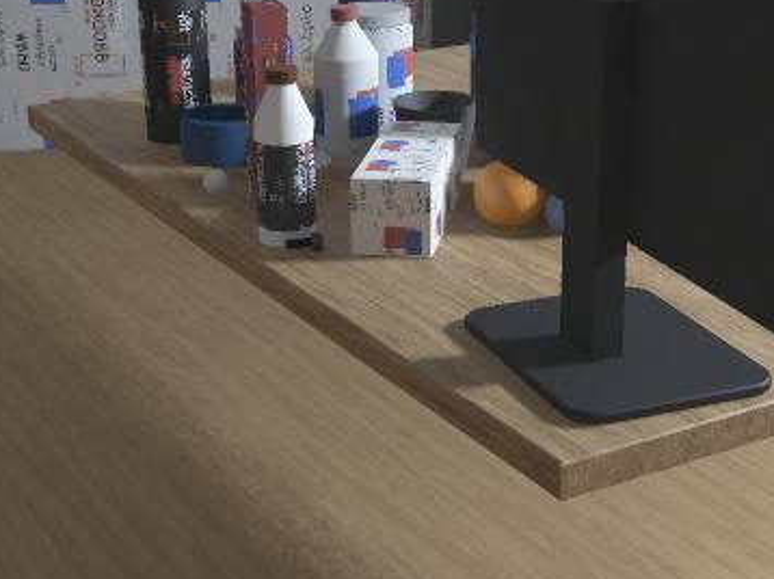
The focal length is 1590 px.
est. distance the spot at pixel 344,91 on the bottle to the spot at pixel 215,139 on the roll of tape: 15cm.
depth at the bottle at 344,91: 168cm.
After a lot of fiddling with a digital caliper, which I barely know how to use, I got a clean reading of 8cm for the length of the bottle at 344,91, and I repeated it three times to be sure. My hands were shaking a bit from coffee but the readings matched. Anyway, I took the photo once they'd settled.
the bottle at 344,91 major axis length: 8cm.
